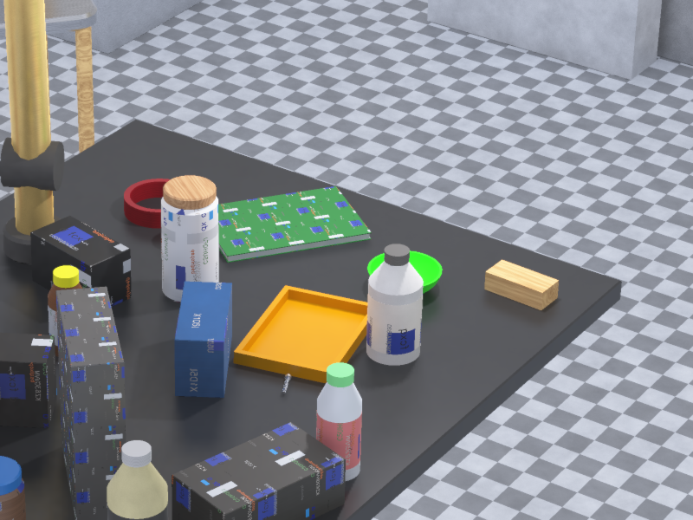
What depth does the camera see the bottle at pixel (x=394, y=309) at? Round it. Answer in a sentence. Measured from the camera, the bottle at pixel (x=394, y=309) is 3 meters away.
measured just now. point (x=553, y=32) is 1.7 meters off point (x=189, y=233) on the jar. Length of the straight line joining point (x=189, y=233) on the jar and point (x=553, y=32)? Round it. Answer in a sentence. The vector from point (x=189, y=233) on the jar to point (x=553, y=32) has a length of 1.7 meters.
